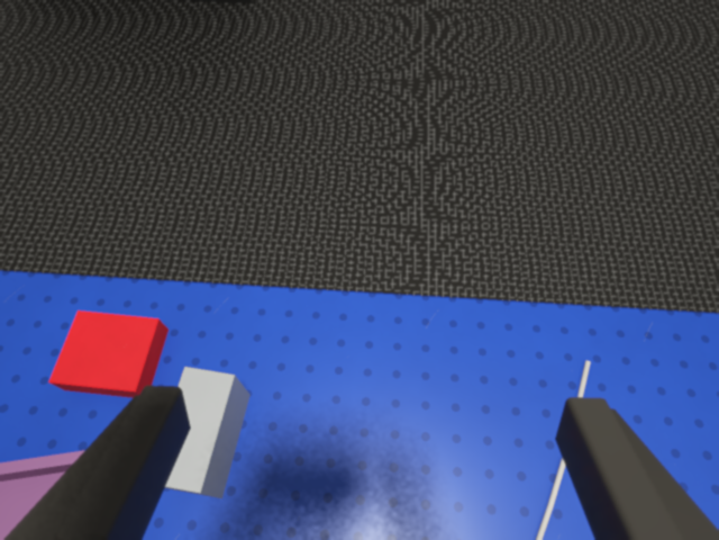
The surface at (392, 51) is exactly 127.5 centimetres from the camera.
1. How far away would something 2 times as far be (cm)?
255cm
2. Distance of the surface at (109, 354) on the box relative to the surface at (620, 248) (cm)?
About 98.7cm
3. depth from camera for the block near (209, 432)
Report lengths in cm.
About 23.6cm
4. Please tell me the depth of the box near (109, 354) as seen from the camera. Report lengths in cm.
About 27.8cm
